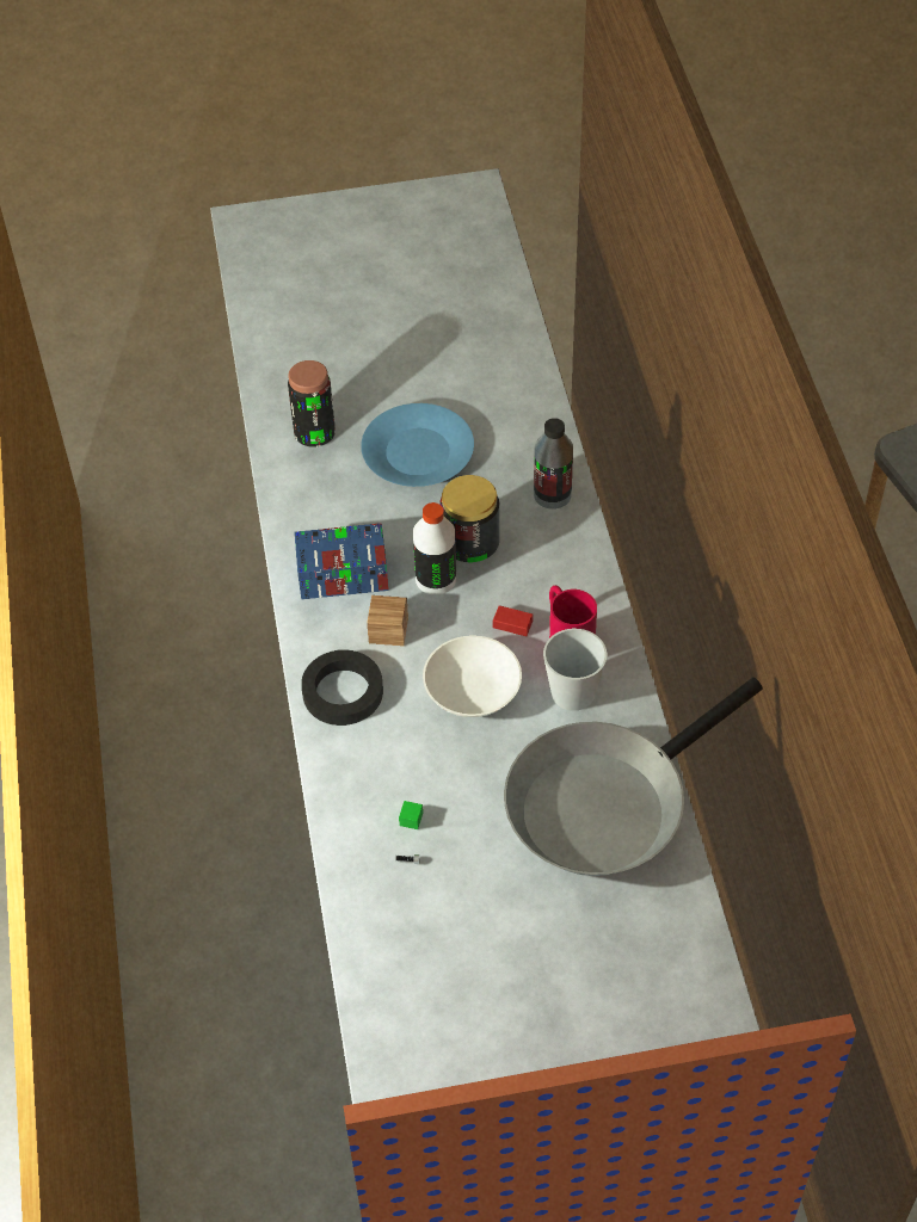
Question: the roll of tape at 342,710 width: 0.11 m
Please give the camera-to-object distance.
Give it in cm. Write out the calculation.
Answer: True size ≈ 11.0 cm (from the question)
Opposite edges: (302, 693), (381, 682)
Size in the image = √((381 − 302)² + (693 − 682)²) = 80 px
Focal length ≈ 1930 px
Depth = focal length × true size / size in the image = 1930 × 11.0 / 80 = 265.4 cm
